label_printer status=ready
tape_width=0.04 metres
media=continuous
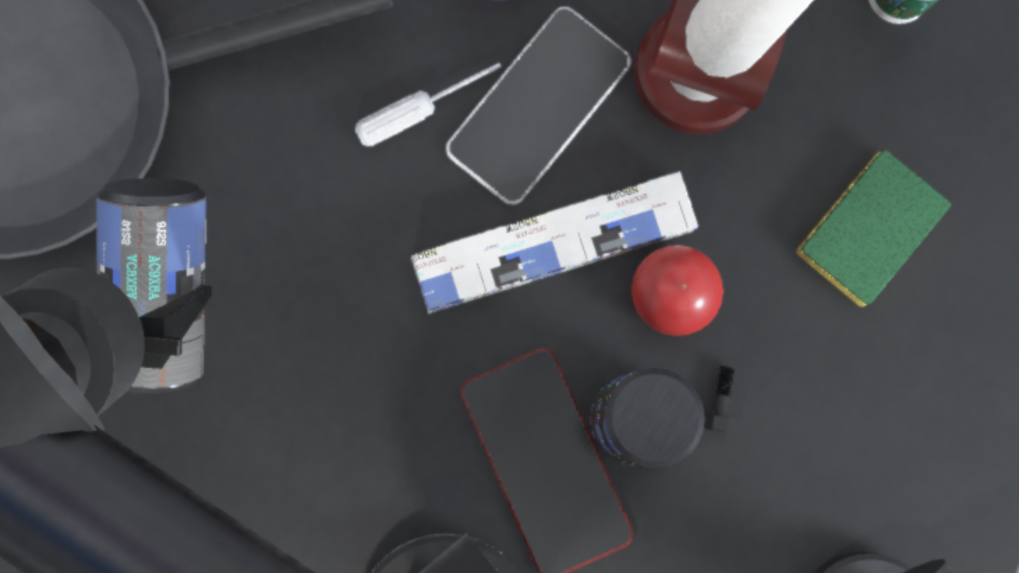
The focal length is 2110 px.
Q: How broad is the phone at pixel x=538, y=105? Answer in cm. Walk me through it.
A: Depth ≈ 154.9 cm
Edges: (502, 76), (574, 134)
Size in the image = √((574 - 502)² + (134 - 76)²) = 92 px
True size = depth · size in the image / focal length = 154.9 · 92 / 2110 = 6.8 cm
